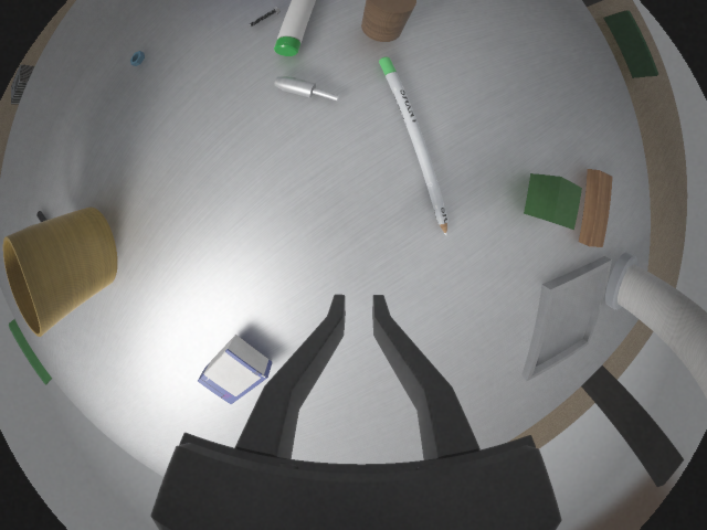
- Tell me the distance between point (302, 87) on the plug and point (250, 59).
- I'd say 5.4 cm.
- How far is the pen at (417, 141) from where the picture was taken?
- Approximately 14.2 cm.
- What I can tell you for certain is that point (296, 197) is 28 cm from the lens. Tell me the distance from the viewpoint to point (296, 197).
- 28 cm, as you mentioned.
